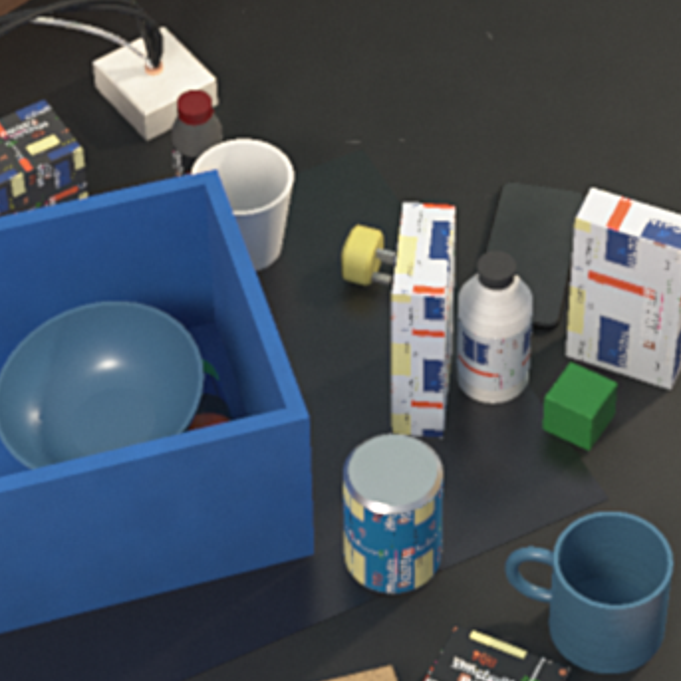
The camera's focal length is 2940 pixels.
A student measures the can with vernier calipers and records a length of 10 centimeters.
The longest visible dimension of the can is 10 centimeters.
